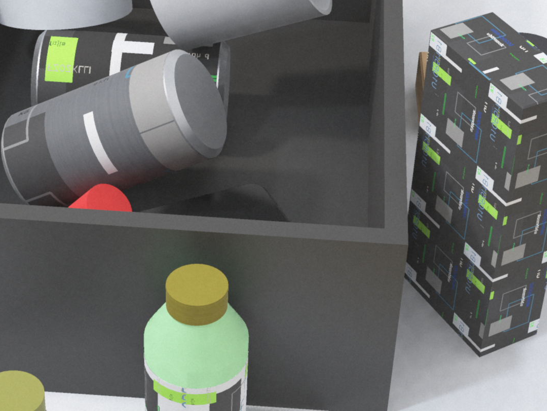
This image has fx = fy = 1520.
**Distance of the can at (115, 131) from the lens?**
866 mm

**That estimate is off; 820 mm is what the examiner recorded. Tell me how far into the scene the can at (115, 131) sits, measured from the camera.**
820 mm

